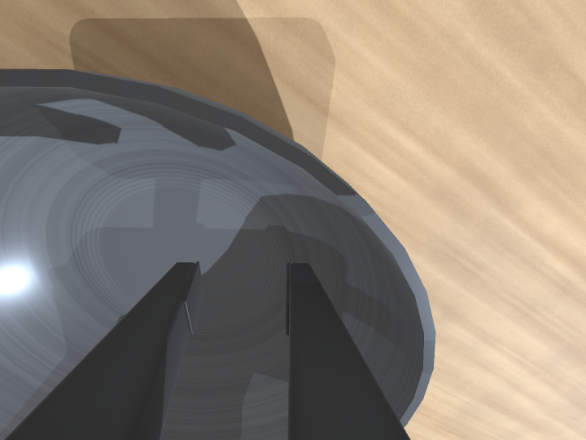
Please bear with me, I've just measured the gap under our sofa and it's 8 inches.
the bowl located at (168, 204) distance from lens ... 6 inches.
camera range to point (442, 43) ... 4 inches.
